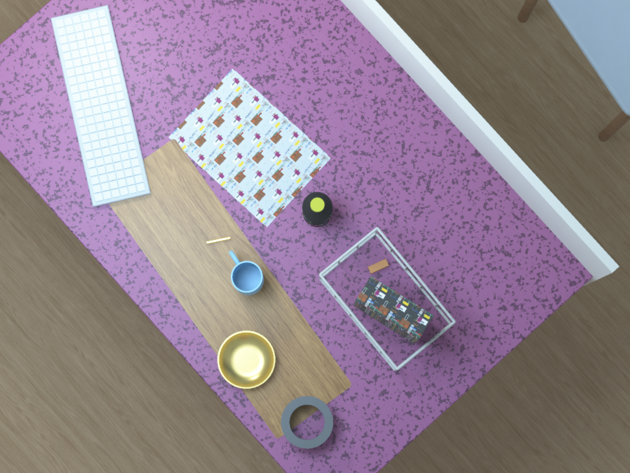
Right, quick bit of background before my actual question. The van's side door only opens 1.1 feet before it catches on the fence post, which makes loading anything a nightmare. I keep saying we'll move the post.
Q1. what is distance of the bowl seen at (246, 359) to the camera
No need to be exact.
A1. Along the camera's viewing axis, the bowl seen at (246, 359) is 13 feet out.

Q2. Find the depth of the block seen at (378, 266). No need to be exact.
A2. Seen from the camera, the block seen at (378, 266) lies at a depth of 13 feet.

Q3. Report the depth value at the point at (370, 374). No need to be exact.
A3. The distance between the lens and the point at (370, 374) is 13 feet.

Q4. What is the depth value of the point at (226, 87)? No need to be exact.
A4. Relative to the camera, the point at (226, 87) sits at a depth of 13 feet.

